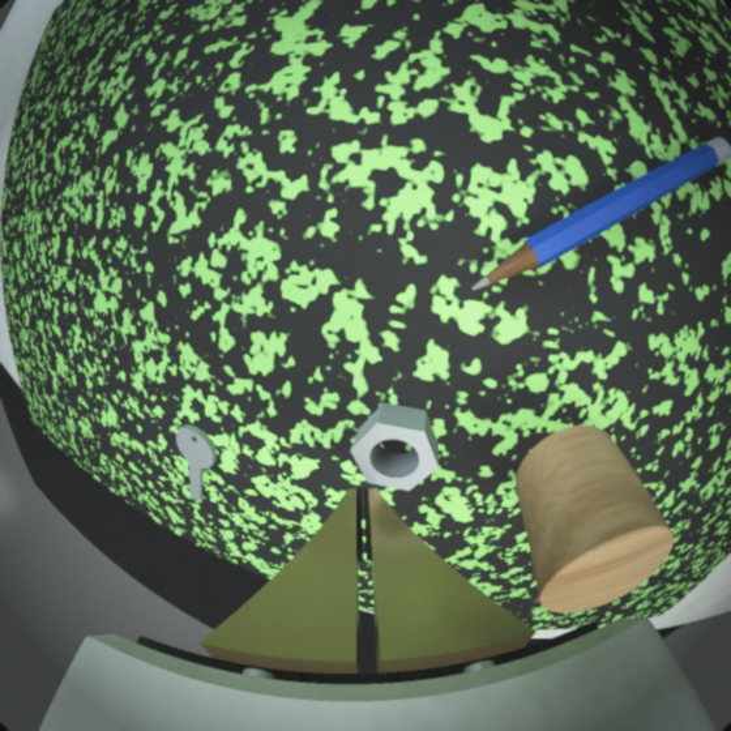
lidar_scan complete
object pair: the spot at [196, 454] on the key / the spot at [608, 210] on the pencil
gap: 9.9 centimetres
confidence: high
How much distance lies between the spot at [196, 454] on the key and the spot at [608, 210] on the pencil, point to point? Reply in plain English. A string stretched from the spot at [196, 454] on the key to the spot at [608, 210] on the pencil would measure 9.9 centimetres.
